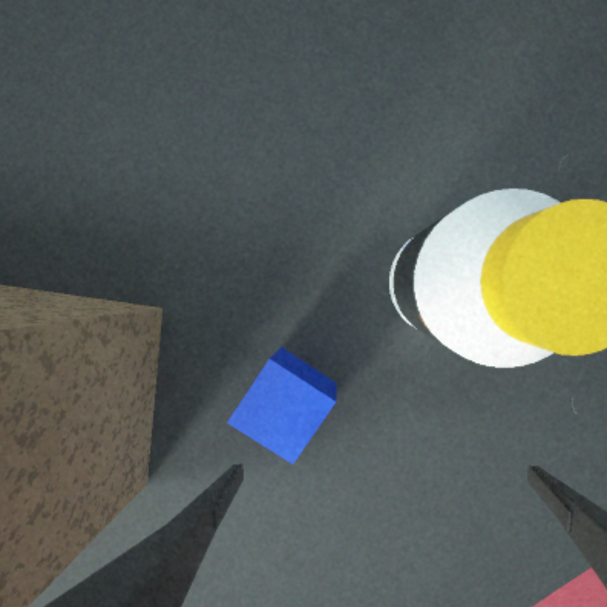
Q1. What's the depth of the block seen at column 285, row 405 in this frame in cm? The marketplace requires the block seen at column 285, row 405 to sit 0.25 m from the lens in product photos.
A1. 16.1 centimetres

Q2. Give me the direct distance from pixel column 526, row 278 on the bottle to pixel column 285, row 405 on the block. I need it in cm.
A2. 10.8 centimetres

